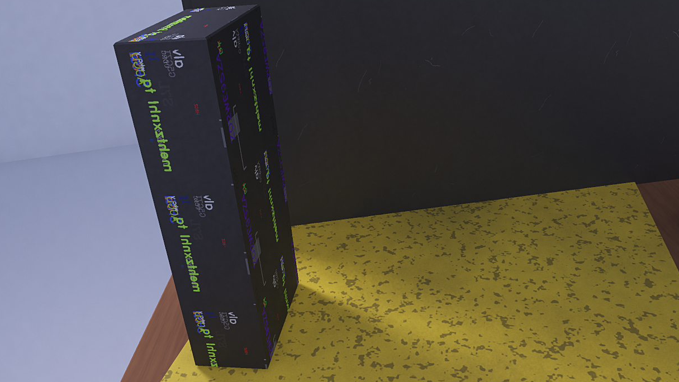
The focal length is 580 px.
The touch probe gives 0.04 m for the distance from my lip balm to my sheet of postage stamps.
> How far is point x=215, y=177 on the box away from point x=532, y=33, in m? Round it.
~0.26 m
